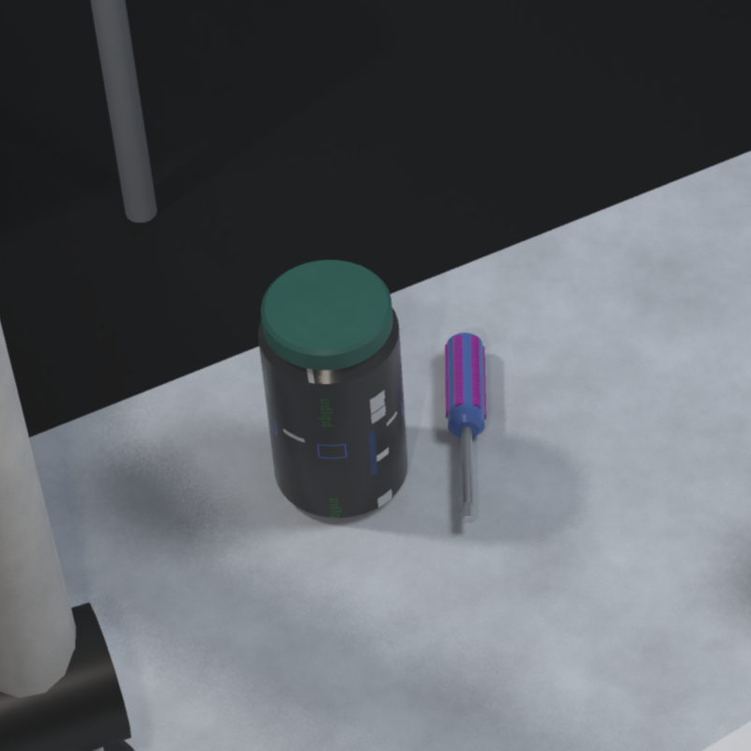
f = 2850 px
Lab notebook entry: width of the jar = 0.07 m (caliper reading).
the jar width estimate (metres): 0.07
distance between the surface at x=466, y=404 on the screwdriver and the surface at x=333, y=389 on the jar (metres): 0.13
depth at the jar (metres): 1.42
